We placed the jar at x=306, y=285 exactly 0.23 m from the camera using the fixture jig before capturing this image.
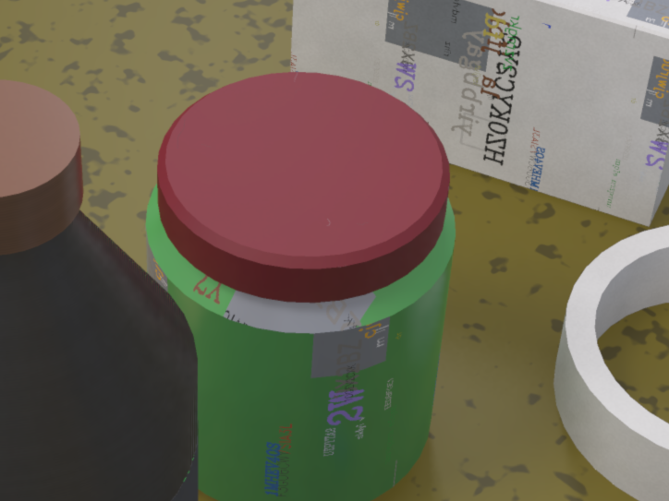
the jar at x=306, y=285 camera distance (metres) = 0.23
